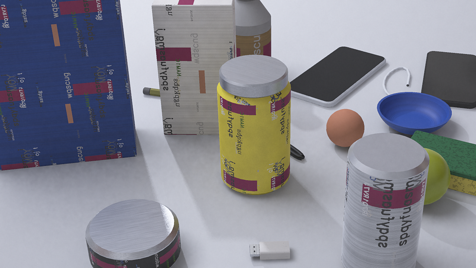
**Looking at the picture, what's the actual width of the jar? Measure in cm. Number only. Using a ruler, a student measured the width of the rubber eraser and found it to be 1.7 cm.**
7.1

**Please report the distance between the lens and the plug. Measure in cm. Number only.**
66.5

